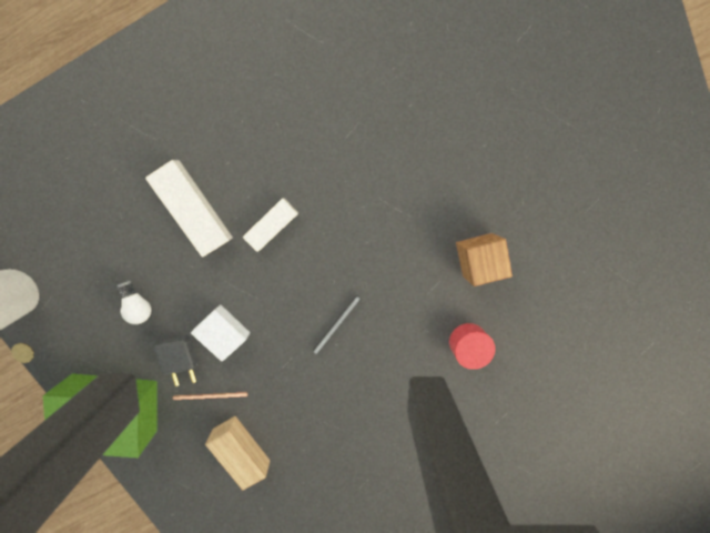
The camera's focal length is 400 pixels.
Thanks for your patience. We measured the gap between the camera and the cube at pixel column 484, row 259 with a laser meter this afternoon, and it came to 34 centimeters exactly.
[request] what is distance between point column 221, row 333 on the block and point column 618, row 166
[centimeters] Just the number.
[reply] 38.7
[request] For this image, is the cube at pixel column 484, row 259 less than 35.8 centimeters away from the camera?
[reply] yes
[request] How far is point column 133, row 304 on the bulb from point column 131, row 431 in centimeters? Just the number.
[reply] 11.4
